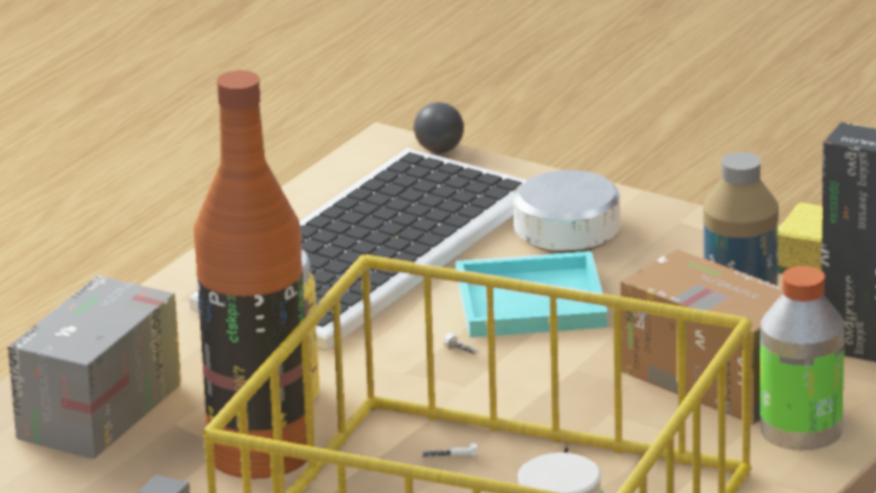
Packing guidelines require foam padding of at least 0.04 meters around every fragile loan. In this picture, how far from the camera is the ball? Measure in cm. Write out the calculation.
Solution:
Actual size ~ 4.1 cm
Edge pixels: (413, 128), (463, 128)
Apparent size = 463 - 413 = 50 px
Focal length ~ 4280 px
Depth = focal length * actual size / apparent size = 4280 * 4.1 / 50 = 351.0 cm
